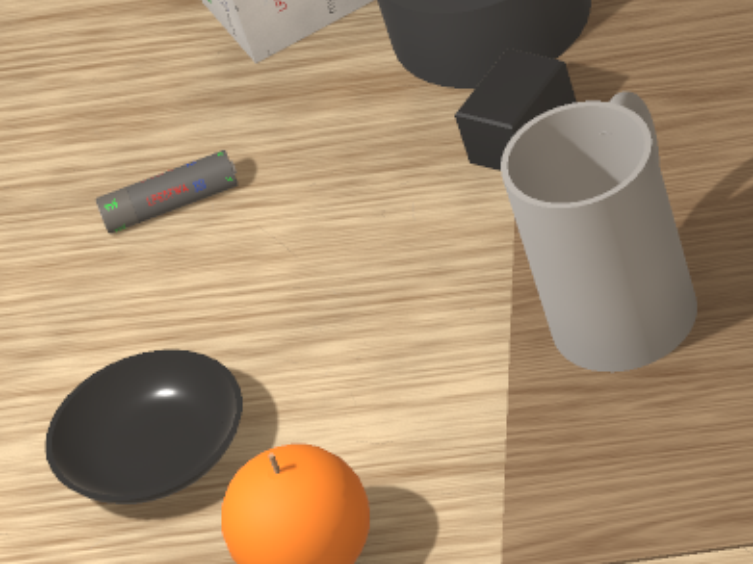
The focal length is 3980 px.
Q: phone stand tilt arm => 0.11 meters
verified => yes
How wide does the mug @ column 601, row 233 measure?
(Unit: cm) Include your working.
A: Distance ≈ 170.4 cm
Edge pixels: (525, 255), (673, 218)
Size in the image = sqrt((673 - 525)^2 + (255 - 218)^2) = 153 px
Real size = distance * size in the image / focal length = 170.4 * 153 / 3980 = 6.6 cm
